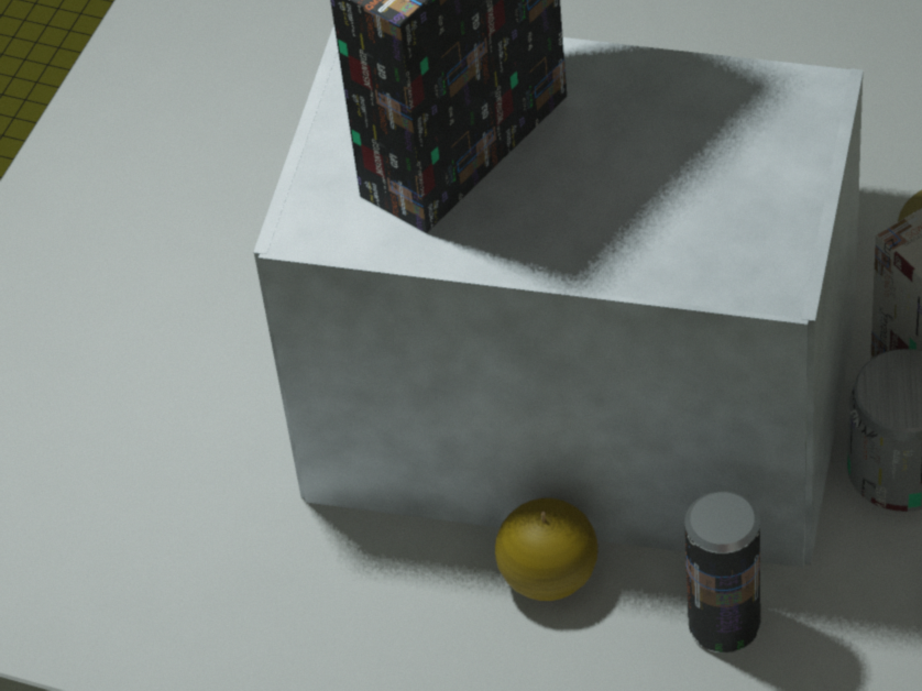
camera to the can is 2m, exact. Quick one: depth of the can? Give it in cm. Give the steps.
Distance = 200.0 cm (from the question)
No estimate is needed, so the answer is 200.0 cm.
